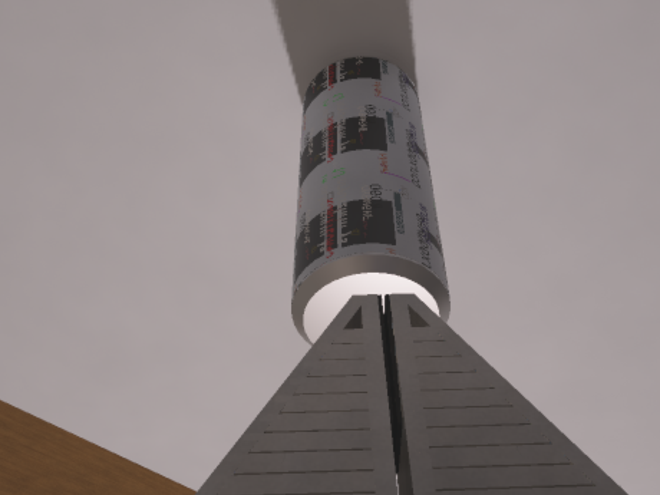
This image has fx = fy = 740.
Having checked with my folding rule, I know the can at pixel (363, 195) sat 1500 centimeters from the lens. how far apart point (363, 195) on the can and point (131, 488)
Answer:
224 centimeters
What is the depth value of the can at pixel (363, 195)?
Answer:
1500 centimeters can't be right. It looks like about 25.2 centimeters.
